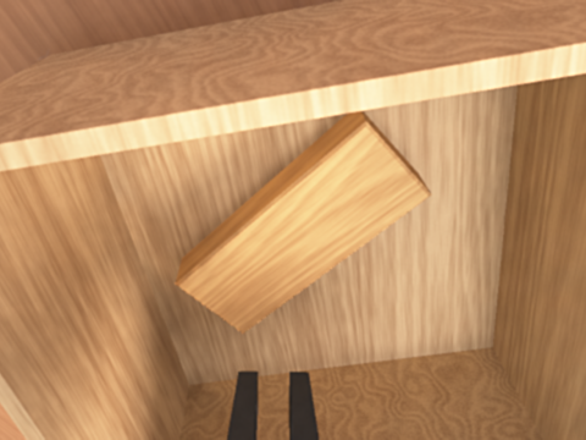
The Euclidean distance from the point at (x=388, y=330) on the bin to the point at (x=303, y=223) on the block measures 7.6 cm.
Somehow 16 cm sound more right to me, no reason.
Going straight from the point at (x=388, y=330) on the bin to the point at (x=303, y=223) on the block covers 7.6 cm.
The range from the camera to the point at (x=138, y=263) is 17.2 cm.
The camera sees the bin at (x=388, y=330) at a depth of 19.8 cm.
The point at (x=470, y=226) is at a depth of 17.3 cm.
